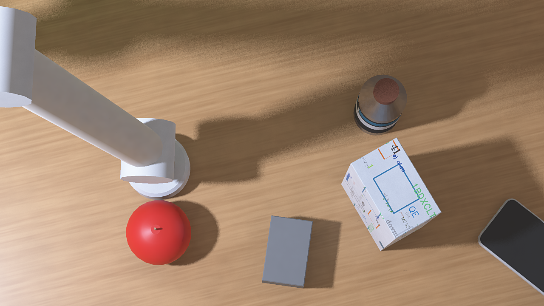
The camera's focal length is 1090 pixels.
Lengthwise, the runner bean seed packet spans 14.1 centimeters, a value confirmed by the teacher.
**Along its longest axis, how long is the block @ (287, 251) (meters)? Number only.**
0.08

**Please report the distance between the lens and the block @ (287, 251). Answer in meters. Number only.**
1.35

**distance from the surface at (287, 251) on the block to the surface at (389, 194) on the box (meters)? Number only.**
0.17

